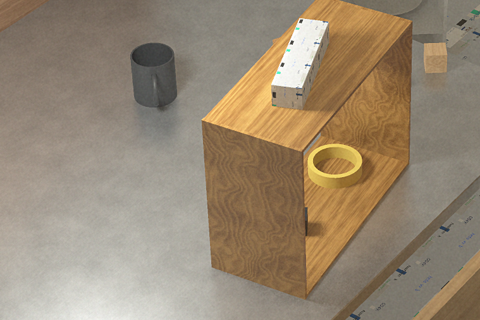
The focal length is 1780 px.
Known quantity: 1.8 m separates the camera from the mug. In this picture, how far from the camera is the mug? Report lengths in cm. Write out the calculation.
Distance = 180.0 cm (from the question)
No estimate is needed, so the answer is 180.0 cm.
